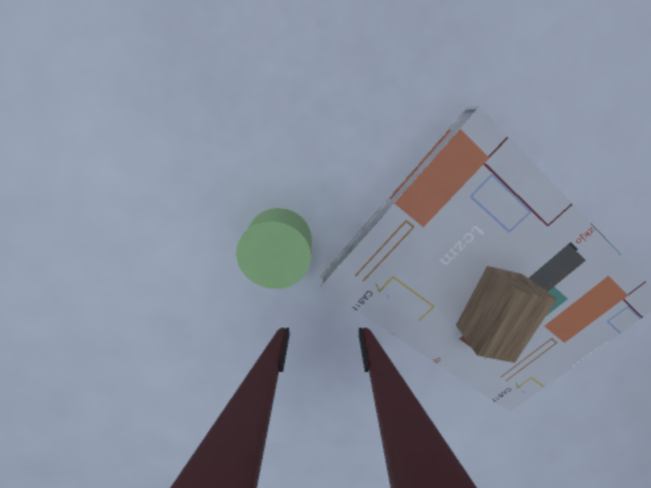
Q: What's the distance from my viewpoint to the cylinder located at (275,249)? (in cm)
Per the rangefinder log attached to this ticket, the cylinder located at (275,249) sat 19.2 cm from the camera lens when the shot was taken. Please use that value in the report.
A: 19.2 cm.
